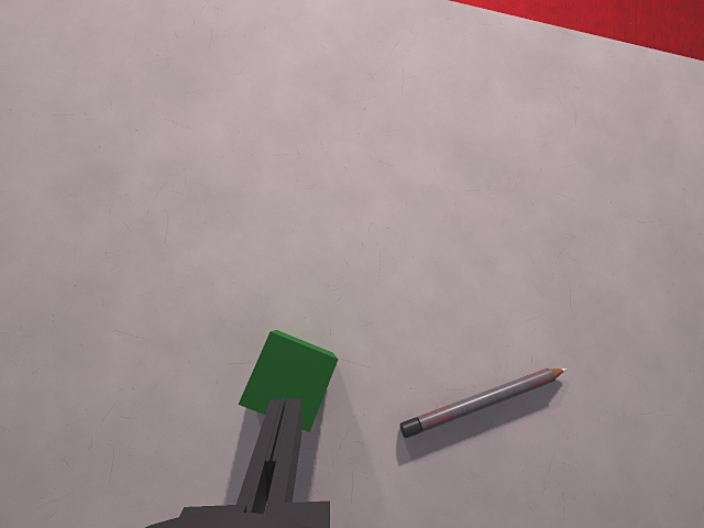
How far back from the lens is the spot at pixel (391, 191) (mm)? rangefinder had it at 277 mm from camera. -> 277
